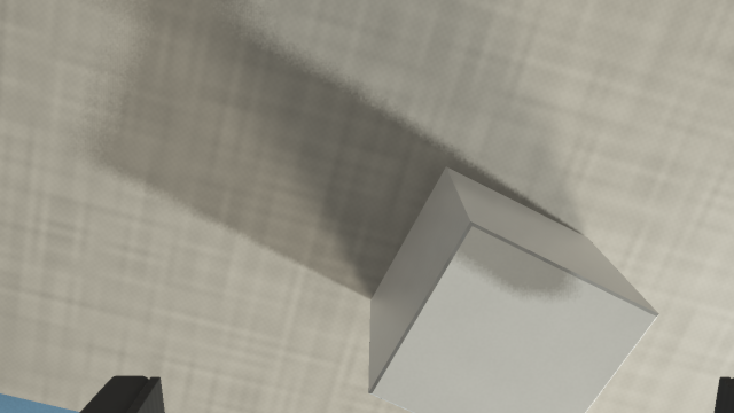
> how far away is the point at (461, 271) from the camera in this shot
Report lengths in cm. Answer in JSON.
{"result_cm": 13}
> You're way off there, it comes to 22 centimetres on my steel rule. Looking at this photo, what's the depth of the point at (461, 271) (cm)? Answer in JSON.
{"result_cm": 22}
